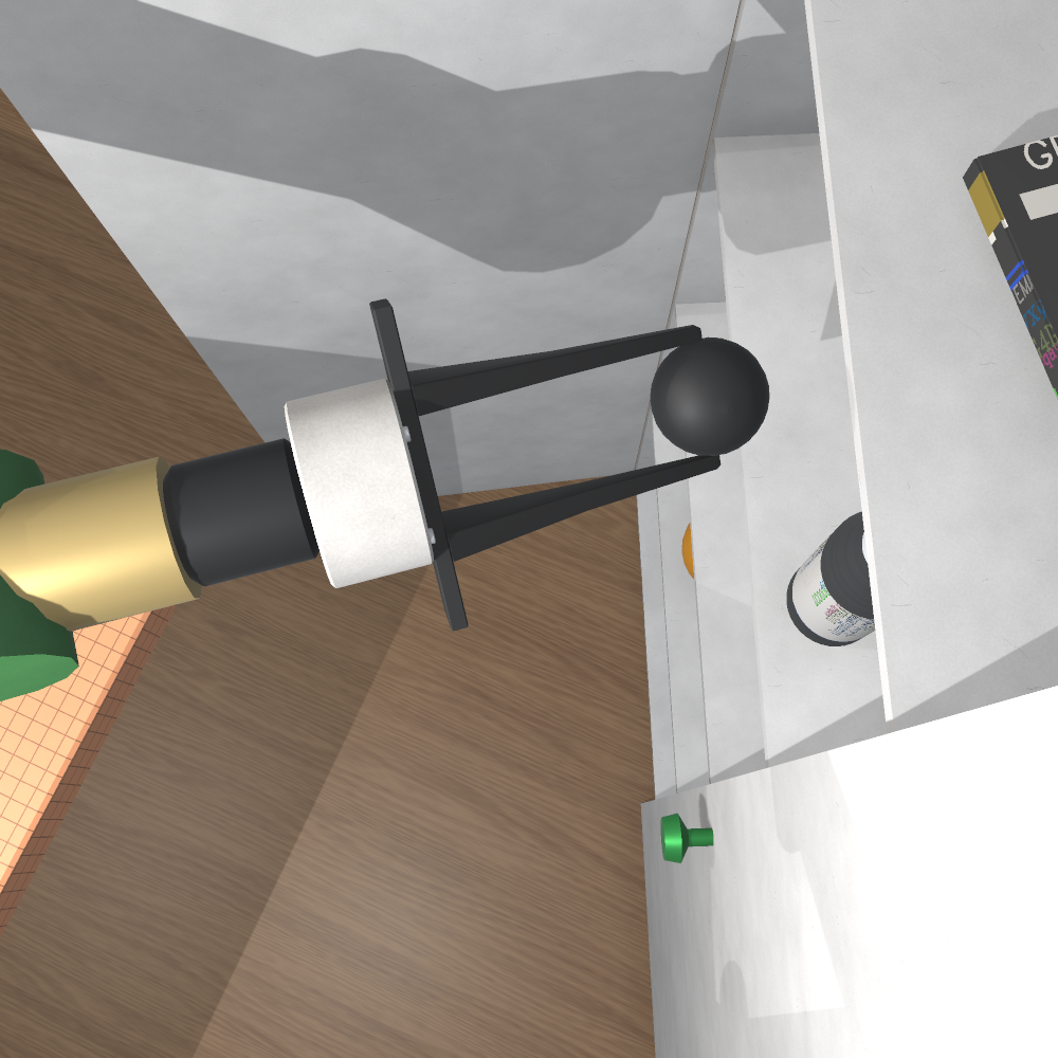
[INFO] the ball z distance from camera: 36.8 centimetres.
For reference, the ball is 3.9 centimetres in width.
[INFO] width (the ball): 3.9 centimetres.
